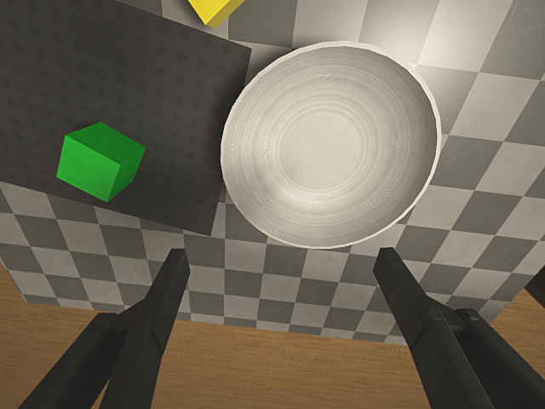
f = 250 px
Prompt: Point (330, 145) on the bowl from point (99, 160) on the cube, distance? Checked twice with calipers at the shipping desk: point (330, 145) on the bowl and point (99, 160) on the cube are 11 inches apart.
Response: In the real scene, point (330, 145) on the bowl and point (99, 160) on the cube are separated by 11 inches, point to point.

